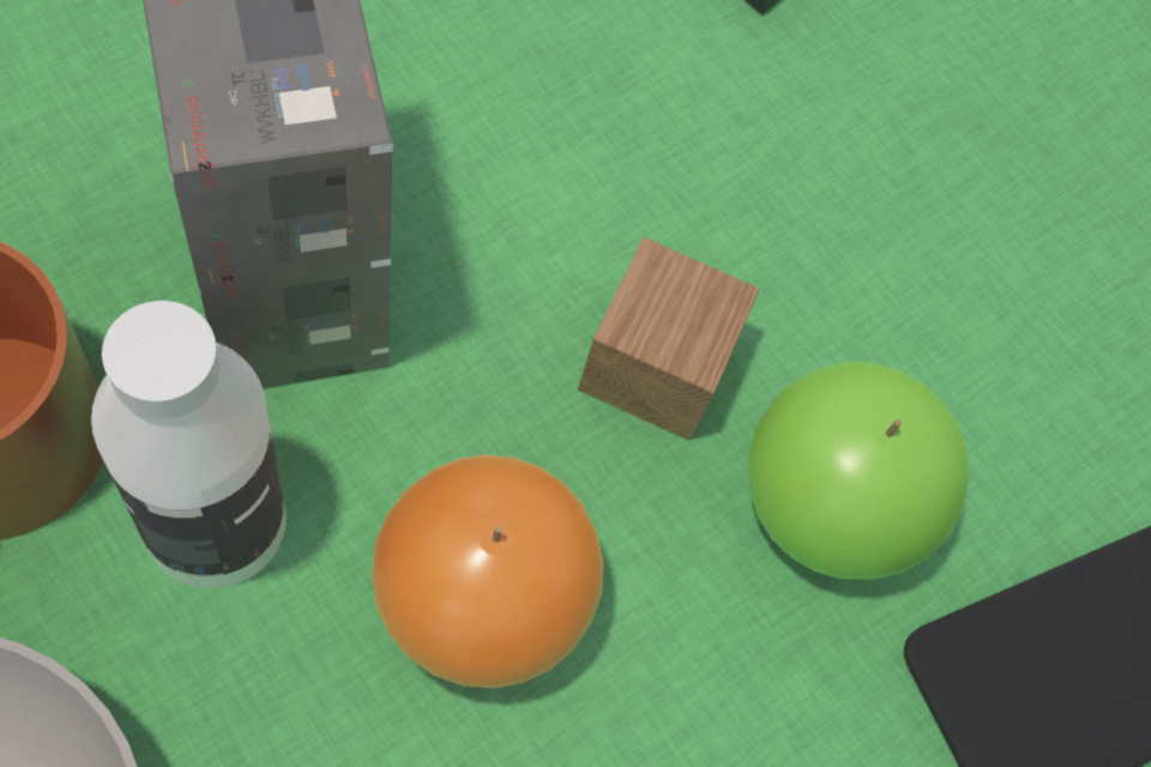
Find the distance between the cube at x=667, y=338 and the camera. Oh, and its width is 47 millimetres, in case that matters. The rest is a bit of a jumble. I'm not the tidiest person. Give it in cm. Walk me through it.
Real size = 4.7 cm (your figure)
Opposite edges: (606, 312), (726, 365)
Size in pixels = sqrt((726 - 606)^2 + (365 - 312)^2) = 131 px
Focal length ≈ 1470 px
Depth = focal length * real size / size in pixels = 1470 * 4.7 / 131 = 52.7 cm
